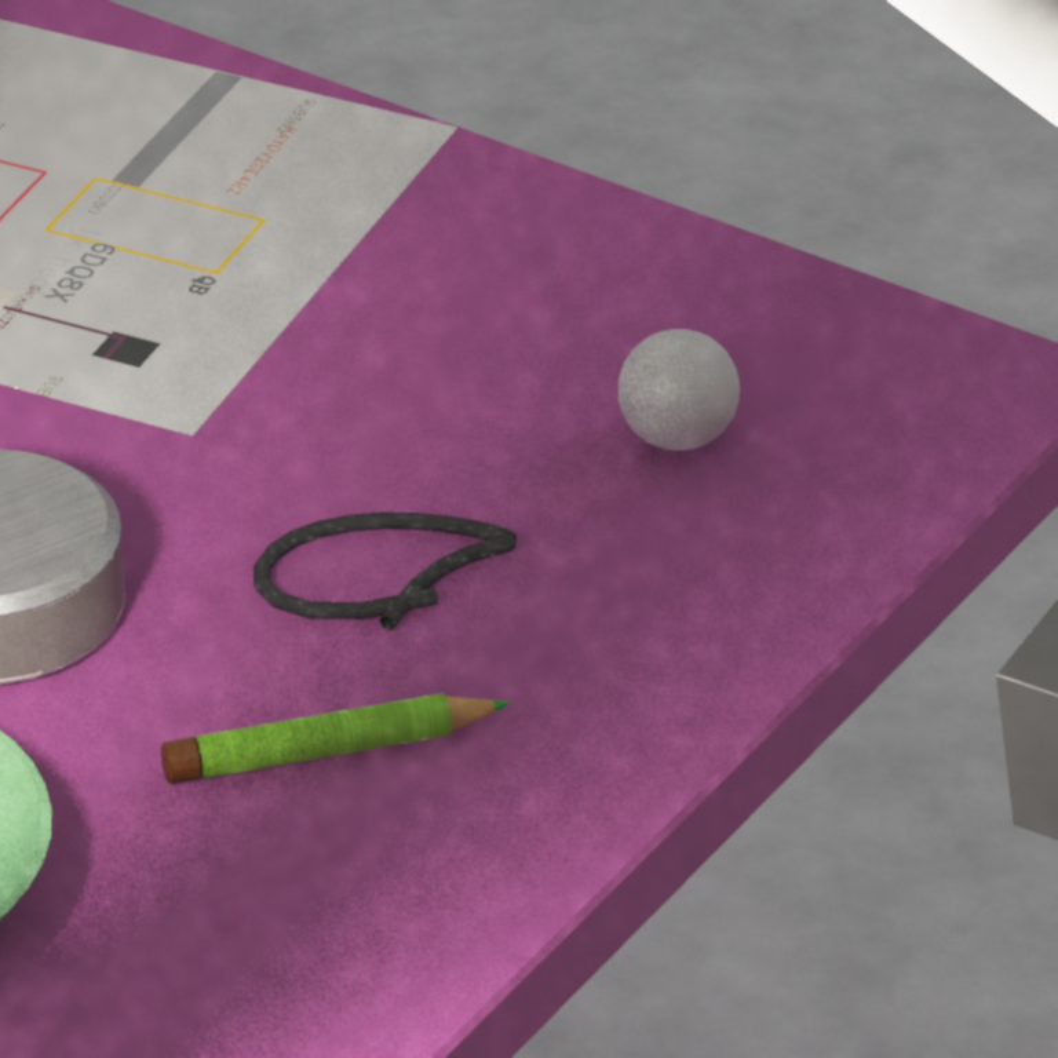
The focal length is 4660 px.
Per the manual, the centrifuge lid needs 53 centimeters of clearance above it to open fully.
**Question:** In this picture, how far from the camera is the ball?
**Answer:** Roughly 151 centimeters

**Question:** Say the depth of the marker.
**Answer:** Roughly 140 centimeters

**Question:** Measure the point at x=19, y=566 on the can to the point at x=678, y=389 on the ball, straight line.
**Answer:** Roughly 23 centimeters

